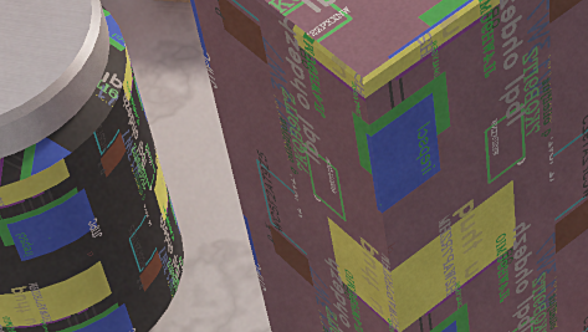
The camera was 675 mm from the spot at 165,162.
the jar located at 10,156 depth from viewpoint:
529 mm.
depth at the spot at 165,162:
675 mm.
